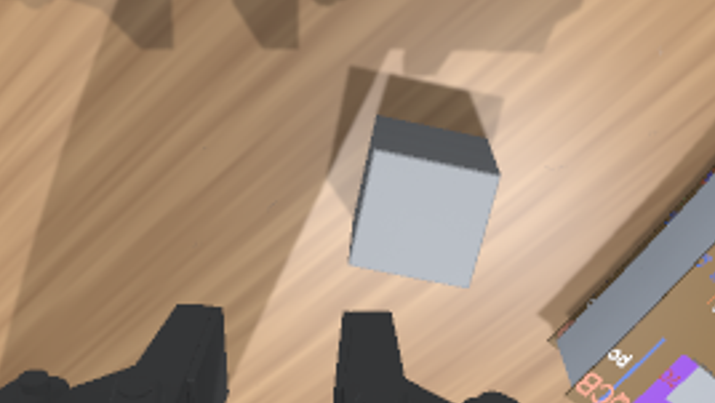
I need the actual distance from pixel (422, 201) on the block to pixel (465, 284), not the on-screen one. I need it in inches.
1 inch.
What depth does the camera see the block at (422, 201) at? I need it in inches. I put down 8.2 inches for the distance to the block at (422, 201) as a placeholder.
7.9 inches.
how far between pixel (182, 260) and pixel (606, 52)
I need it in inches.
5.2 inches.
